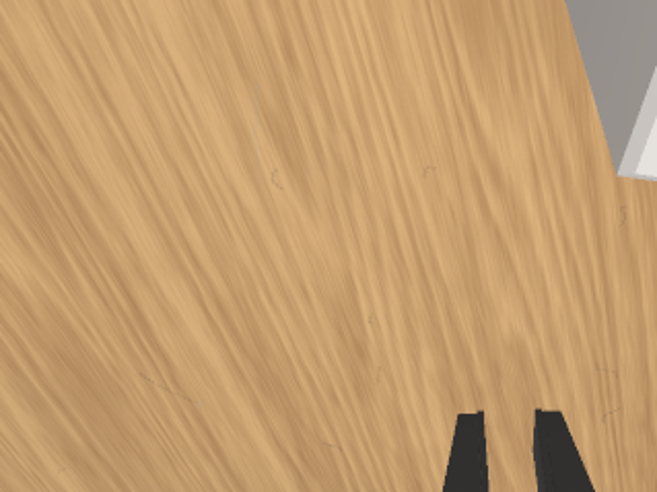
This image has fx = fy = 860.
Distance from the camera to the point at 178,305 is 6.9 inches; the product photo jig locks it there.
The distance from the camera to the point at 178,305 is 6.9 inches.
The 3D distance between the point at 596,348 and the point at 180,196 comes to 3.5 inches.
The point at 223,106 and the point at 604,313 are 3.3 inches apart.
